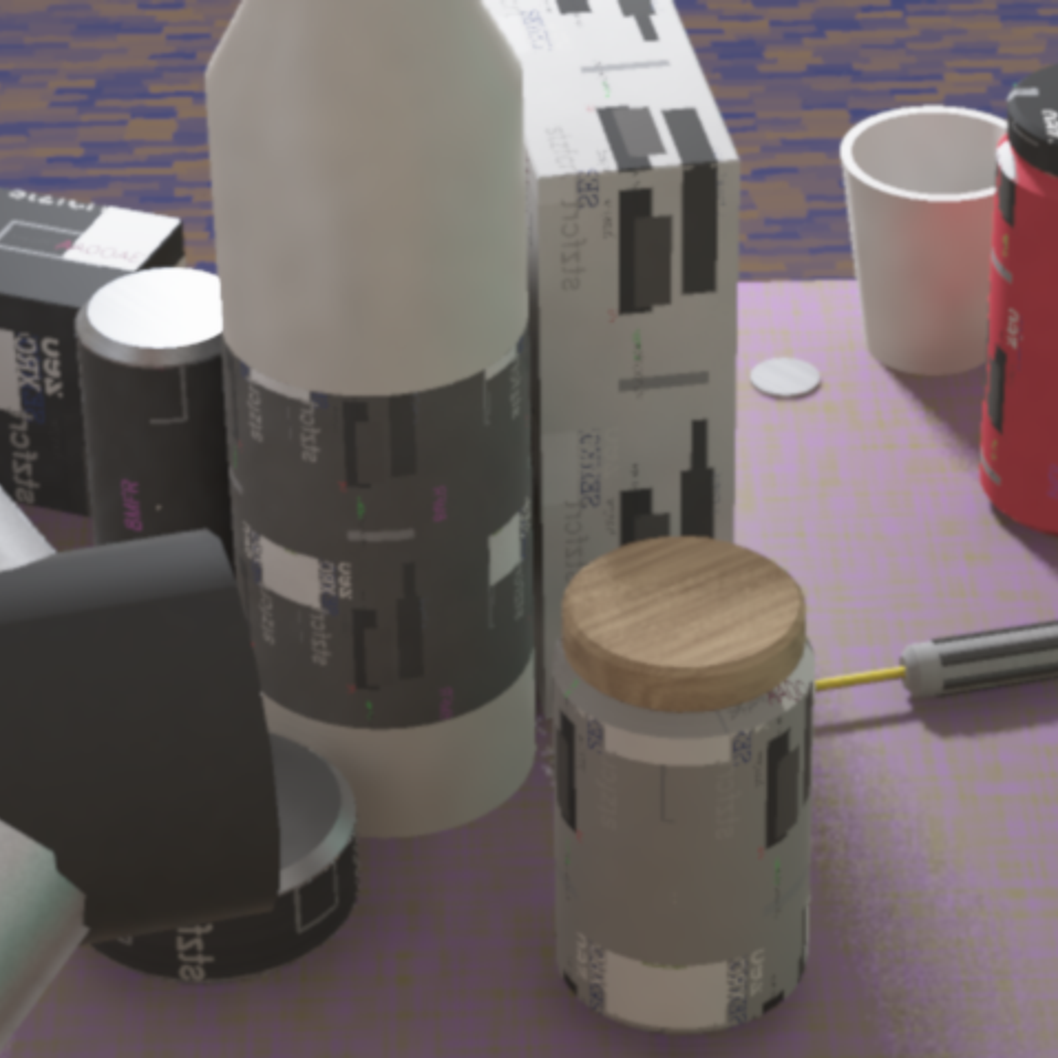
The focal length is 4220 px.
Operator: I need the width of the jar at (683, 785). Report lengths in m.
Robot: 0.07 meters
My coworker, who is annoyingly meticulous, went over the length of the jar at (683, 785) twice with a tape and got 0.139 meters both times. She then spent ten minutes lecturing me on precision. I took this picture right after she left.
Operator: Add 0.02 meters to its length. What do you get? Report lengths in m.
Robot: 0.159 meters
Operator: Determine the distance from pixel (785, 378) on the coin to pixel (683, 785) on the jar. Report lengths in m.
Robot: 0.369 meters
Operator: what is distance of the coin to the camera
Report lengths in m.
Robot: 1.474 meters
